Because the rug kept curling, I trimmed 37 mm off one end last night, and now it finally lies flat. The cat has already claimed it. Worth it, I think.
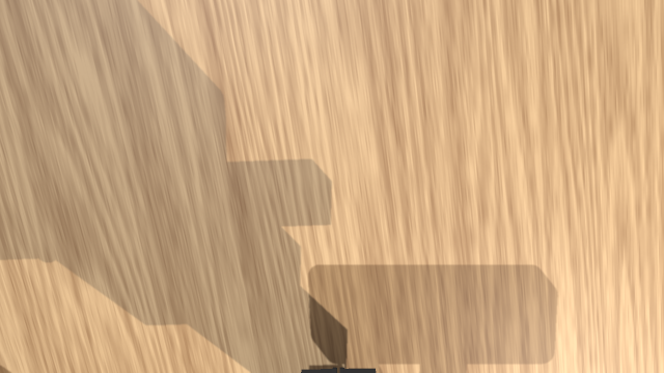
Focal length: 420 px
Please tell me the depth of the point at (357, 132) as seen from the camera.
~124 mm
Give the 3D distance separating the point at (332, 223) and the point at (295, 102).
~38 mm
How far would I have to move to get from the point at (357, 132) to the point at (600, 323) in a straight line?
~101 mm
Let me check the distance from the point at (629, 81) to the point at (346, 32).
~84 mm
